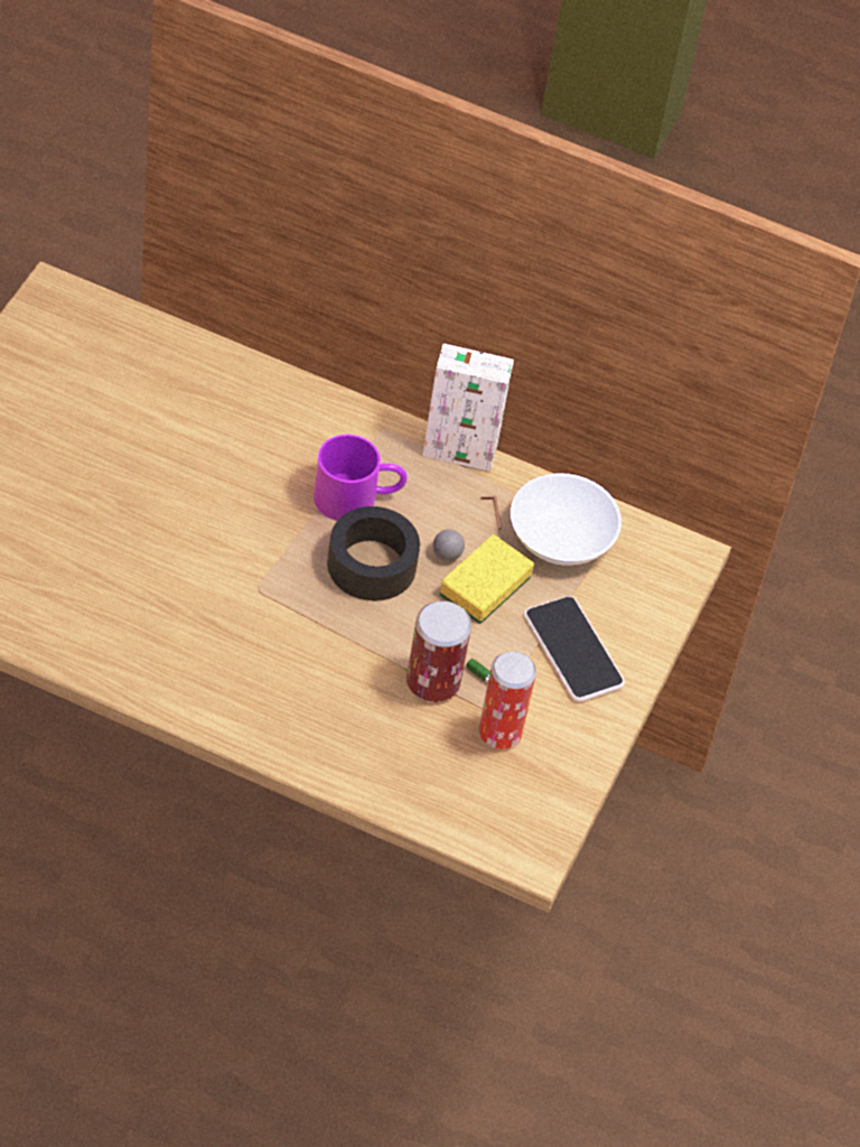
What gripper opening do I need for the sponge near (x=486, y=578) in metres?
Approx. 0.07 metres

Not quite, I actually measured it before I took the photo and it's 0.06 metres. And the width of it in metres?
0.06 metres

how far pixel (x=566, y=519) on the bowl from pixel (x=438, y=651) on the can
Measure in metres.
Approx. 0.3 metres

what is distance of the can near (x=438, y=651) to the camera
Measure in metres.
Approx. 2.93 metres

